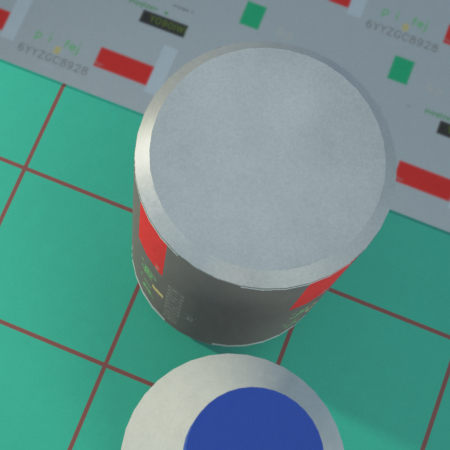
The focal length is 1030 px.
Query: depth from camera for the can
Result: roughly 28.4 cm
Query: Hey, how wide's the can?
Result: roughly 7.3 cm
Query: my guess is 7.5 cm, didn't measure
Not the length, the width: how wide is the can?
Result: roughly 7.3 cm
